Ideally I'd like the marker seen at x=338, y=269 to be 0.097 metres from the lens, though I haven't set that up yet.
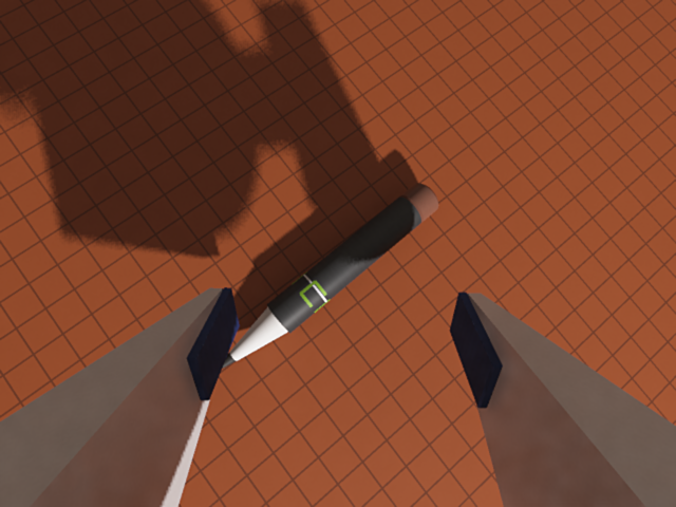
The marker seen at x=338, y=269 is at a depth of 0.116 metres.
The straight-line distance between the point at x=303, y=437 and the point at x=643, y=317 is 0.143 metres.
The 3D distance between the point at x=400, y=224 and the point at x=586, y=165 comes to 0.093 metres.
